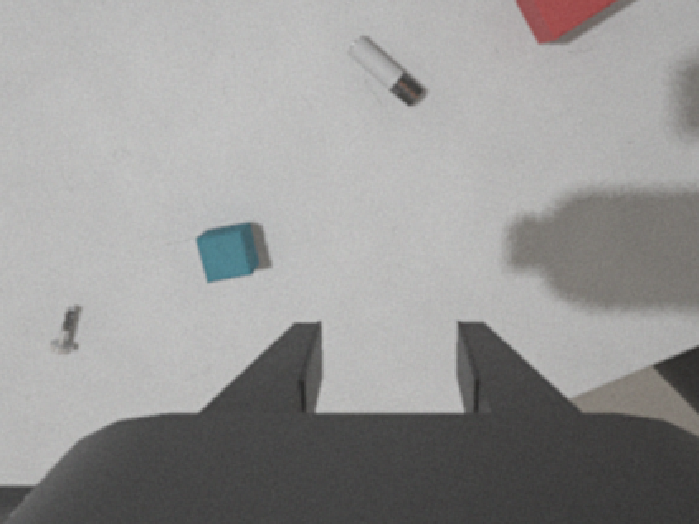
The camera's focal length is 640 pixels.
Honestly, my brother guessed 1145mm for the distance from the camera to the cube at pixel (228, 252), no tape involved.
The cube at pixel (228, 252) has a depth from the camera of 403mm.
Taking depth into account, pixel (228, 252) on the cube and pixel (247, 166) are 59mm apart.
